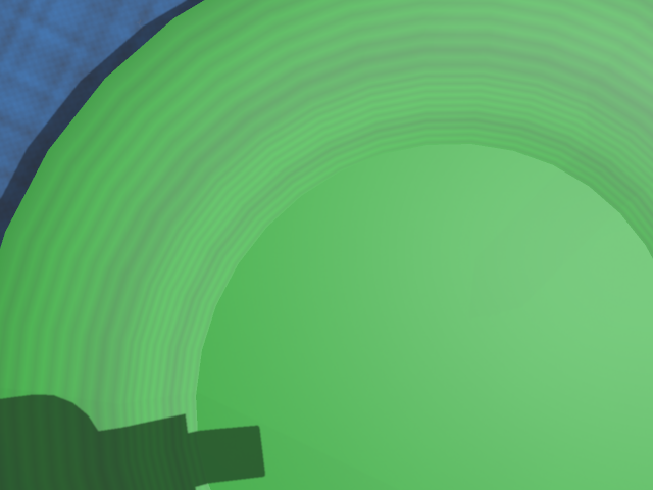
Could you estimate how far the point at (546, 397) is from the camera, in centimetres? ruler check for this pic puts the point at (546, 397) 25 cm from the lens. 25 cm
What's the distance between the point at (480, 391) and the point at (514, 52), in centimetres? 13 cm
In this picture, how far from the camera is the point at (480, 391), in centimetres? 24.6 cm
